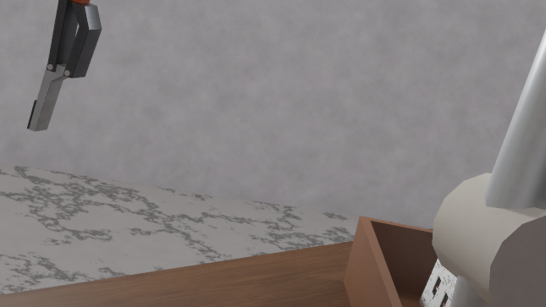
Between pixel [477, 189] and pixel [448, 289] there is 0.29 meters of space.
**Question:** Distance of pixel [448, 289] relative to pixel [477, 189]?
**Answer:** 0.29 meters

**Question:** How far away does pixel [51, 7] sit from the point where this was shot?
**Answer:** 5.5 meters

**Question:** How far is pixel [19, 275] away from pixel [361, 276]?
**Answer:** 2.55 meters

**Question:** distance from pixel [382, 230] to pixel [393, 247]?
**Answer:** 0.02 meters

